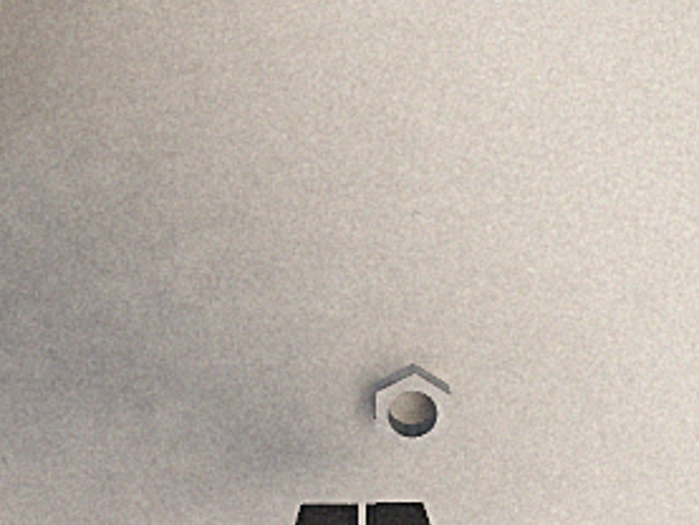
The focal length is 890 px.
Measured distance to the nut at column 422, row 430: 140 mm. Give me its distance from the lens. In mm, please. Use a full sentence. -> The depth of the nut at column 422, row 430 is 140 mm.
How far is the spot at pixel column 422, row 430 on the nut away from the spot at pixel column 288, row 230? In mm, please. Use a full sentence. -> The direct distance between the spot at pixel column 422, row 430 on the nut and the spot at pixel column 288, row 230 works out to 38 mm.
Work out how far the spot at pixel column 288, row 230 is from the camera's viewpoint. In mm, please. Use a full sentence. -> Seen from the camera, the spot at pixel column 288, row 230 lies at a depth of 139 mm.
